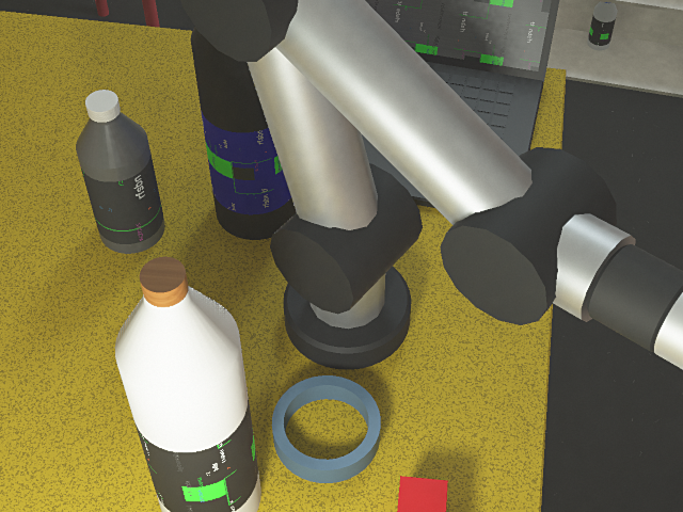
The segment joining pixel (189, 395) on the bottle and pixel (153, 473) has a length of 5.8 inches.
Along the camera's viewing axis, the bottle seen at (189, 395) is 29.2 inches out.
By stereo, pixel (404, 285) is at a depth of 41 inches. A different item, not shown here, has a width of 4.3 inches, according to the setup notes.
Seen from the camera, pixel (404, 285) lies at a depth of 41 inches.
